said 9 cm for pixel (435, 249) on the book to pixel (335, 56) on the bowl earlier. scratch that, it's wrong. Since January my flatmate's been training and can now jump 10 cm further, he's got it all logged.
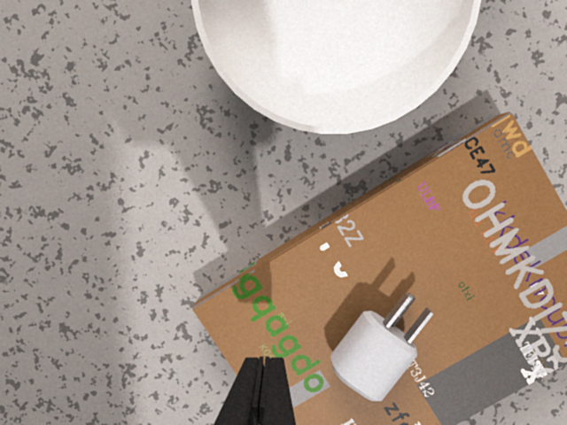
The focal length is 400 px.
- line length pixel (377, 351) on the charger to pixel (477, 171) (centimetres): 10
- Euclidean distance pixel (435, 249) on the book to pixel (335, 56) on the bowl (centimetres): 11
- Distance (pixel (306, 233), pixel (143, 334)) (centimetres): 11
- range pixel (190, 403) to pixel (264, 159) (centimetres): 15
